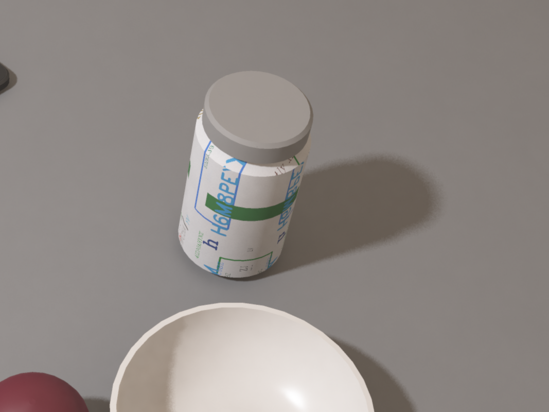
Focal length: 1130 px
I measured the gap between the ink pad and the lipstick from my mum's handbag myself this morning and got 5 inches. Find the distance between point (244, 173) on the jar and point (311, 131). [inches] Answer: The distance is about 6.7 inches.
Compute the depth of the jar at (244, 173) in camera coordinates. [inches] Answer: Close to 22.6 inches.
